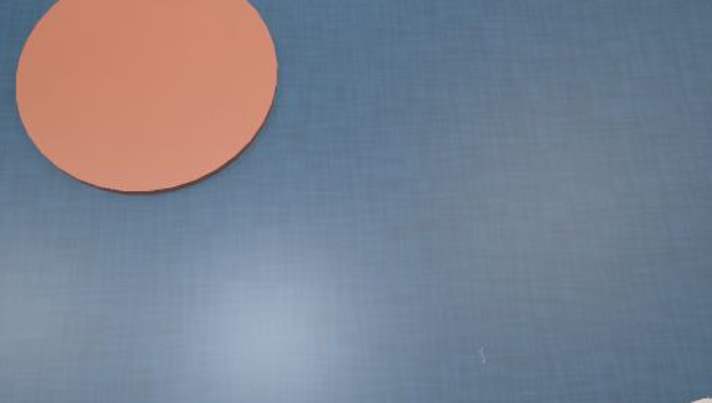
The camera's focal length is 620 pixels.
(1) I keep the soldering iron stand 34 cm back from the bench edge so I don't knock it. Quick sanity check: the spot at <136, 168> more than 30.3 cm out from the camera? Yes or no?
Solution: no
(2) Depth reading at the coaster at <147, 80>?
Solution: 22.9 cm
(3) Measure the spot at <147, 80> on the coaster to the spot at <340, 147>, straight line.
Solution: 7.6 cm
